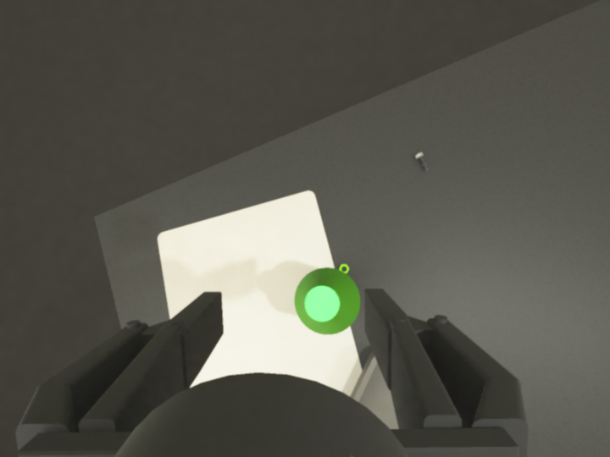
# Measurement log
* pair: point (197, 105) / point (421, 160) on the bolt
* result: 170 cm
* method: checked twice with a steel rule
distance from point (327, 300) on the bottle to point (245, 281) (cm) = 32
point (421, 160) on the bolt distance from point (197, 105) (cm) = 170
